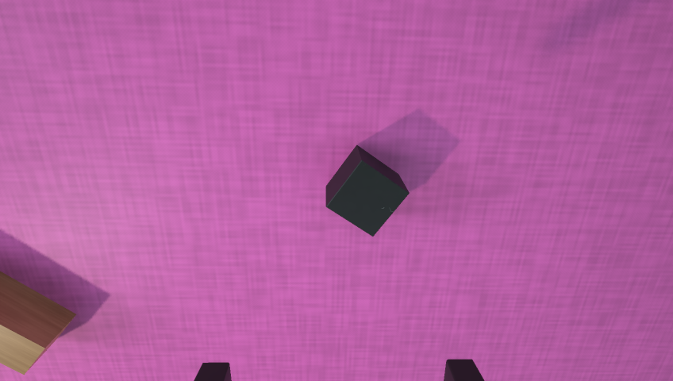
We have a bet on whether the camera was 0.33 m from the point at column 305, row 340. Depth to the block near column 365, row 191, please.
The block near column 365, row 191 sits about 0.221 m away.
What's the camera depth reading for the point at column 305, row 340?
It's 0.309 m away.
